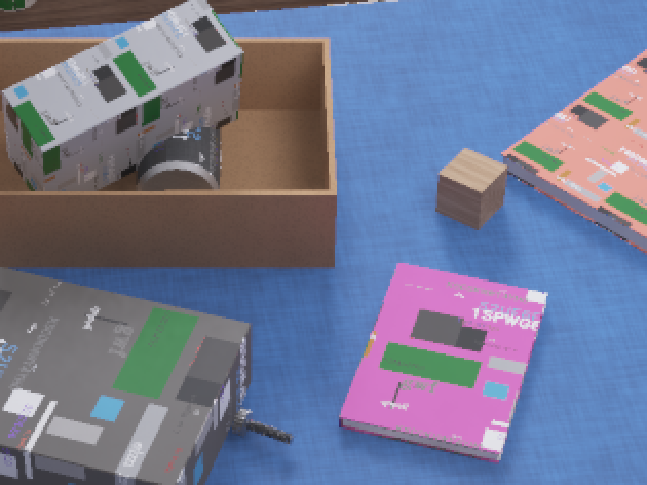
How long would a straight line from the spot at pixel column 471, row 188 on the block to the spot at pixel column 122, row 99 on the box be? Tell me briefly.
I get 0.9 feet.
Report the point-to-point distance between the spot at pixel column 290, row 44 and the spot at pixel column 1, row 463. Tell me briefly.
Around 1.6 feet.
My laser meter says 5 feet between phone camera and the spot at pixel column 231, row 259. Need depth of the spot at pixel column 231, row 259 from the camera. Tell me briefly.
That's 5 feet.
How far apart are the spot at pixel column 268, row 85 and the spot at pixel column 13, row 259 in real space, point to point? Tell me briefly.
I get 0.9 feet.
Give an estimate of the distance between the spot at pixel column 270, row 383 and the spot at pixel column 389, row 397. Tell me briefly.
0.3 feet
